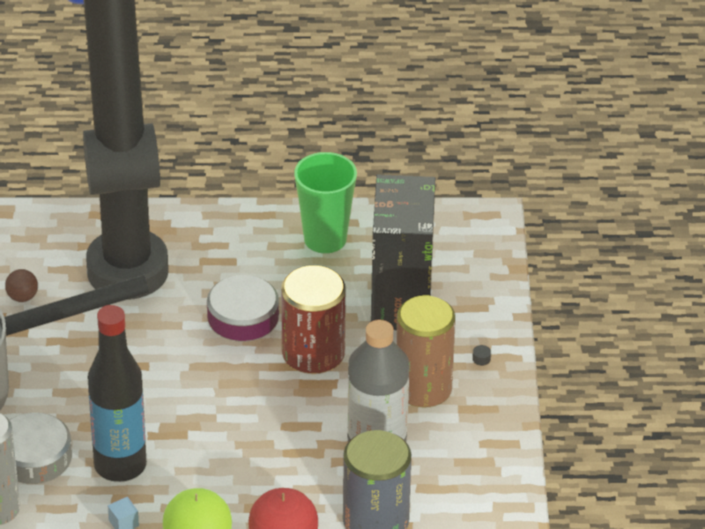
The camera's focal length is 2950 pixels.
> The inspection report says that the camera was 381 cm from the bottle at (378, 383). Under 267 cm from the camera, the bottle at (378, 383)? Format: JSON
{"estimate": false}
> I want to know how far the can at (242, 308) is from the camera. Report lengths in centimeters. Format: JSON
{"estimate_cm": 406}
